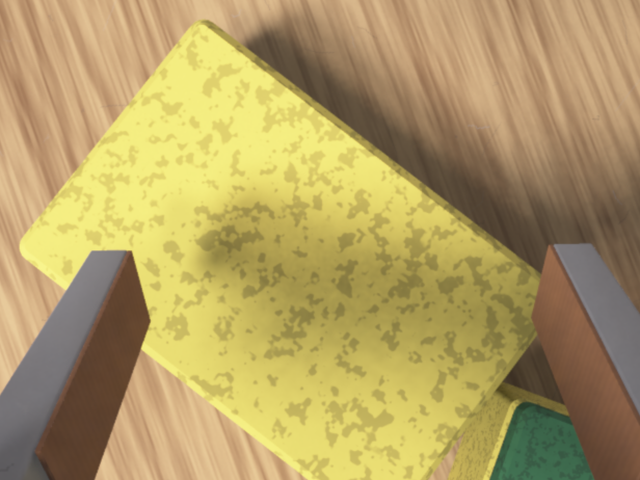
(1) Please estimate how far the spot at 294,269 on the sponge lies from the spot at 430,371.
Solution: 3.5 cm
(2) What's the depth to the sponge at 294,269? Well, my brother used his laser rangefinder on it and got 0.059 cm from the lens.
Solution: 0.059 cm can't be right. It looks like about 12.3 cm.
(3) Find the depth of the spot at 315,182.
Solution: 12.4 cm
